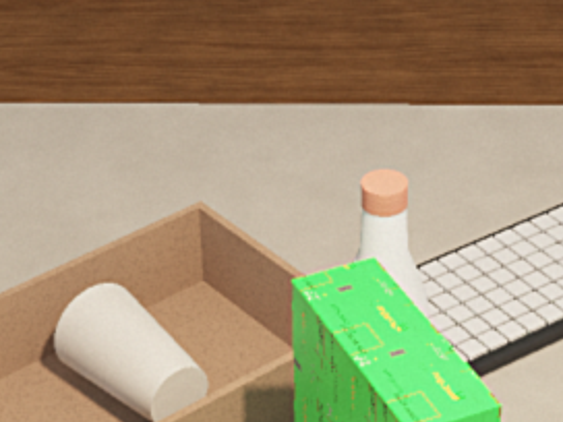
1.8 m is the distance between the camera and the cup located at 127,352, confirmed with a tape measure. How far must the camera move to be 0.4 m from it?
1.4 m
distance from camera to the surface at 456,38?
4.15 m
